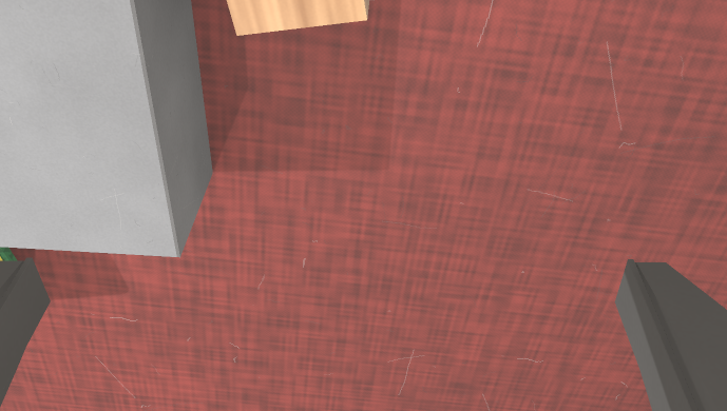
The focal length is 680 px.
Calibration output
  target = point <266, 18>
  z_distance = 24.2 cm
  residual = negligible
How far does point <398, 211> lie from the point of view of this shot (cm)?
35.4

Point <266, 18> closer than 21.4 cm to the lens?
Nope.

